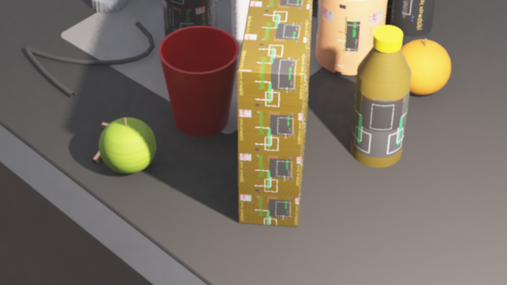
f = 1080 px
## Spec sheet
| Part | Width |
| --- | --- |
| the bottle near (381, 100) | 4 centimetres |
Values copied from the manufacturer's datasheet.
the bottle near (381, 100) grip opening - 4 centimetres.
